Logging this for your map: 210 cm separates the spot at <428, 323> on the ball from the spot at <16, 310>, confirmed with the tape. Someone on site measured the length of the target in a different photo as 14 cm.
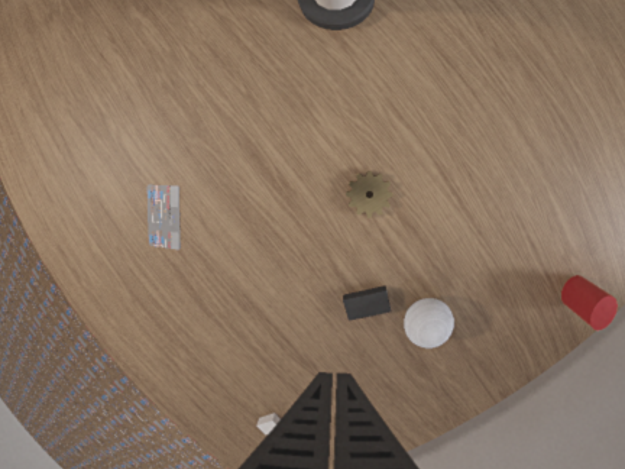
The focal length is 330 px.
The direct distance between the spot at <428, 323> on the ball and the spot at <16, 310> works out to 210 cm.
